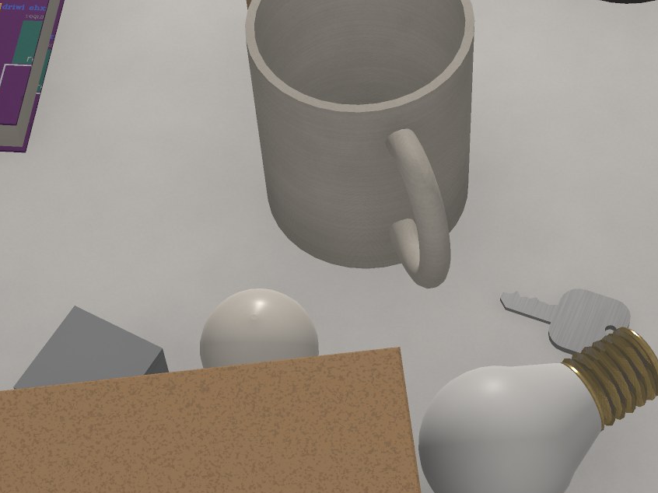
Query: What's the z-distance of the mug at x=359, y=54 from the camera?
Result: 0.588 metres
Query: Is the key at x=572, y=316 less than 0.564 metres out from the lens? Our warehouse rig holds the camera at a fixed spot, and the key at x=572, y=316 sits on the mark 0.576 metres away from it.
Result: no
